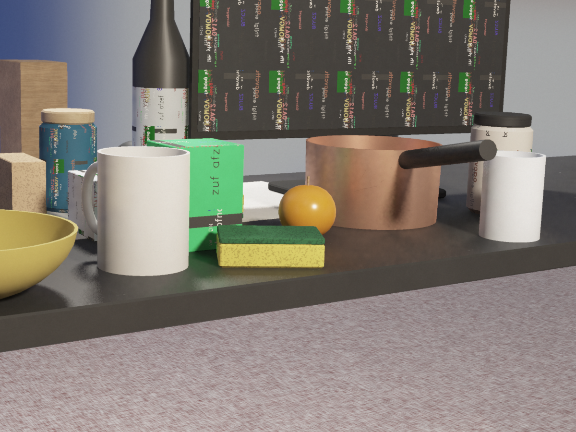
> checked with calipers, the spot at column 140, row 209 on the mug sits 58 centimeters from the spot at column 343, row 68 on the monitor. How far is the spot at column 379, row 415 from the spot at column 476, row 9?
approx. 189.2 centimeters
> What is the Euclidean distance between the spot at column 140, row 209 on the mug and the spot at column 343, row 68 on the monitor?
58 centimeters
